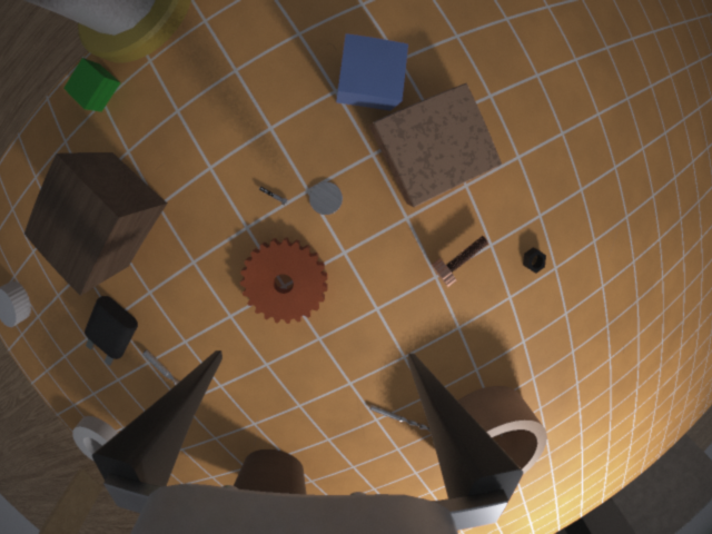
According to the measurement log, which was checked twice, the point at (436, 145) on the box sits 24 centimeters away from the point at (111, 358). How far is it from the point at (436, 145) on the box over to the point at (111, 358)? 24 centimeters.
